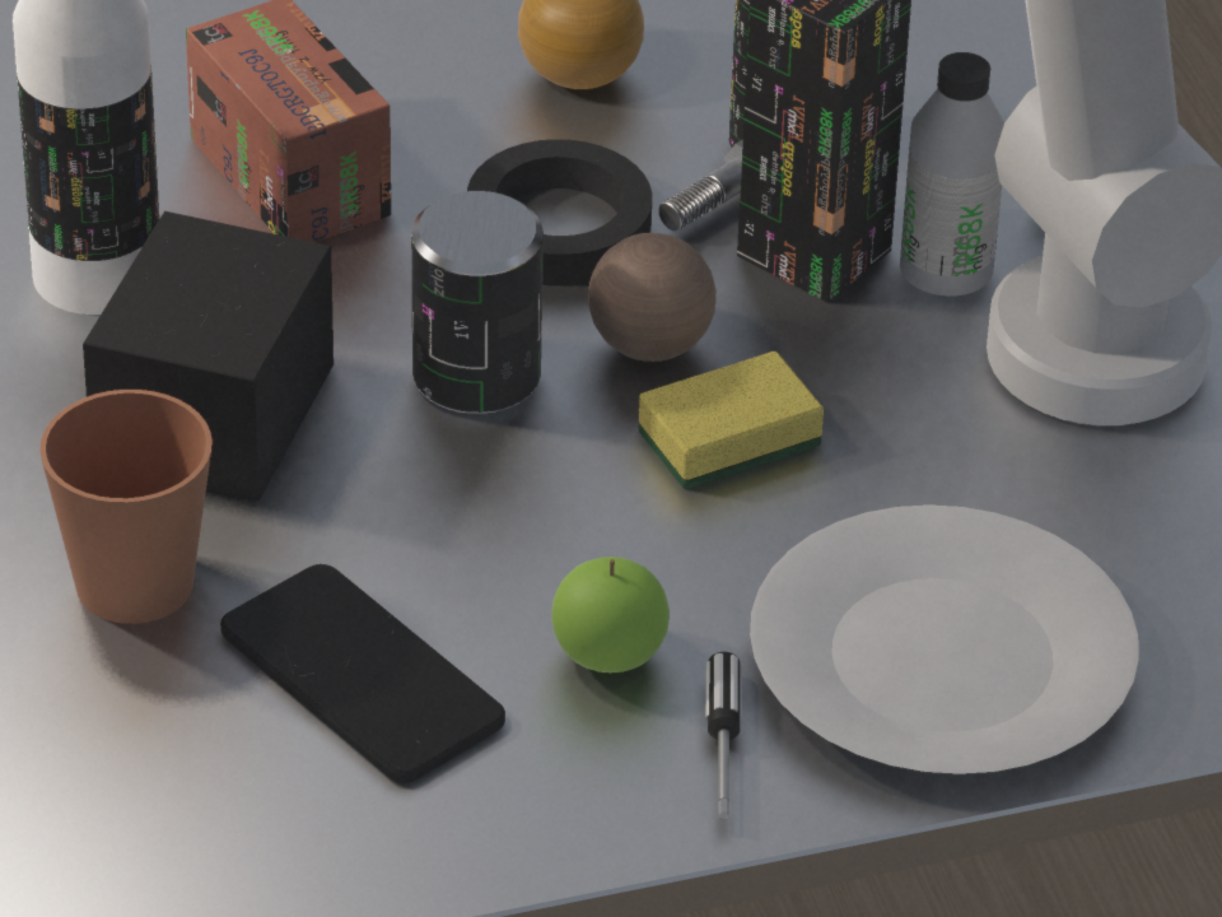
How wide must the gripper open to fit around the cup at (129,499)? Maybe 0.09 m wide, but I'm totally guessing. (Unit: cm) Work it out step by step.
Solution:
Depth ≈ 244.4 cm
Edges: (51, 495), (201, 515)
Size in pixels = √((201 − 51)² + (515 − 495)²) = 151 px
Focal length ≈ 4610 px
True size = depth × size in pixels / focal length = 244.4 × 151 / 4610 = 8.0 cm
